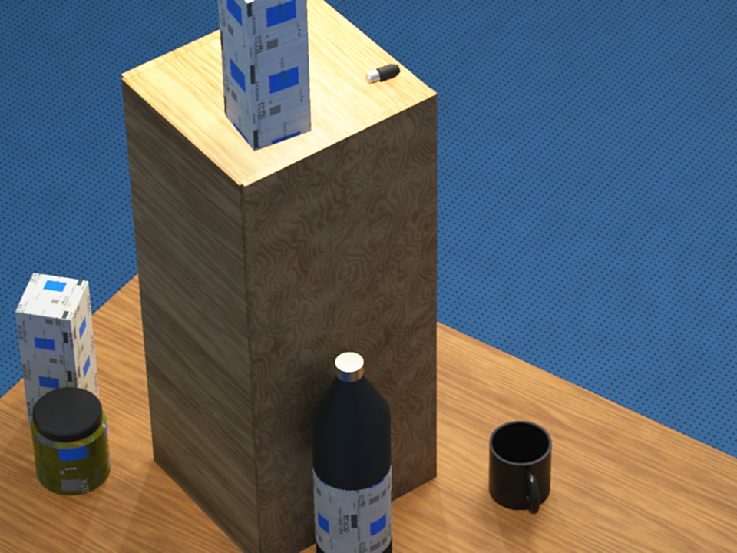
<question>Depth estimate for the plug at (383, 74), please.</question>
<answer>I'd say 3.38 m.</answer>
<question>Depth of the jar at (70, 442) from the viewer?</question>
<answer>Roughly 3.68 m from the viewpoint.</answer>
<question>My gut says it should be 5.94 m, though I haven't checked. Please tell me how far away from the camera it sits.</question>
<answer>Roughly 3.68 m from the viewpoint.</answer>
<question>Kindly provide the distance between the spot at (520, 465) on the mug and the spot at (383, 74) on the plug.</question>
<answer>I'd say 0.55 m.</answer>
